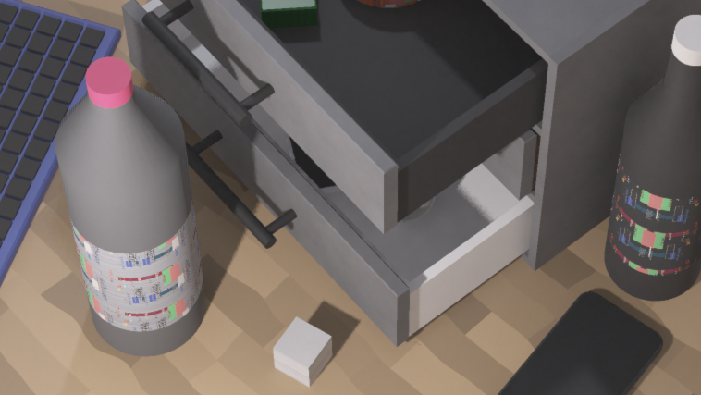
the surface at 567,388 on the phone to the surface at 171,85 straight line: 40 cm
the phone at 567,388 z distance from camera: 177 cm
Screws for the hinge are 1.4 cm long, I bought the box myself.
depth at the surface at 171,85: 187 cm
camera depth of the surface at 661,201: 169 cm
